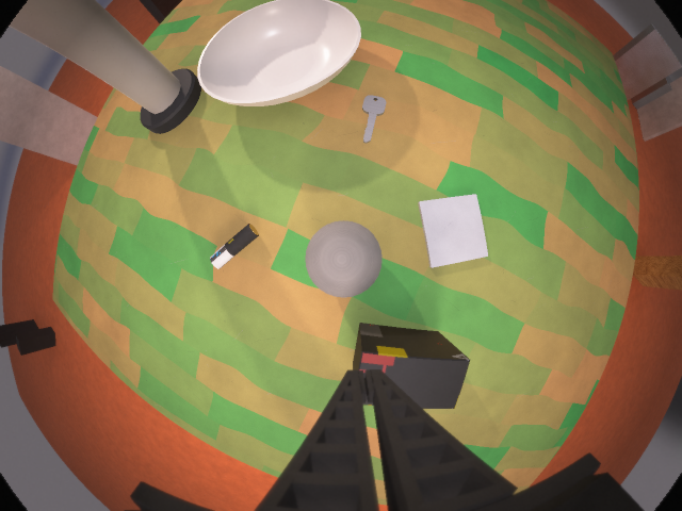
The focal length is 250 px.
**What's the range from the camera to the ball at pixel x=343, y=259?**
6 in

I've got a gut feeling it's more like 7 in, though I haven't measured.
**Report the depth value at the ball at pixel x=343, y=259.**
6 in

